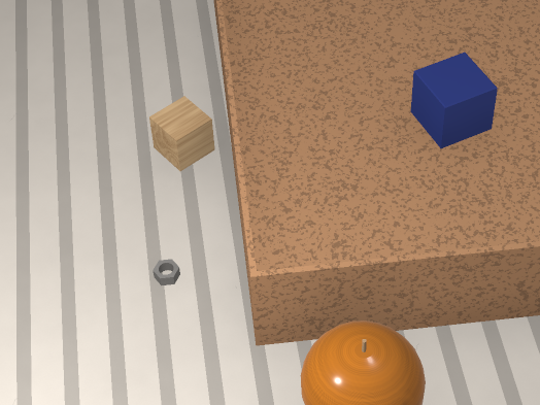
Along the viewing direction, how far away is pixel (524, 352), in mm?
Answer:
Around 804 millimetres
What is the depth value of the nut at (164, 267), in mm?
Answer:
Around 856 millimetres
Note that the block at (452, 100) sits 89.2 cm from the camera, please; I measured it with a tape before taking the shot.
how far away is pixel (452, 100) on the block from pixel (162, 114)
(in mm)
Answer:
Around 214 millimetres
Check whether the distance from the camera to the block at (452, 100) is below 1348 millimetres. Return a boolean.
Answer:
True
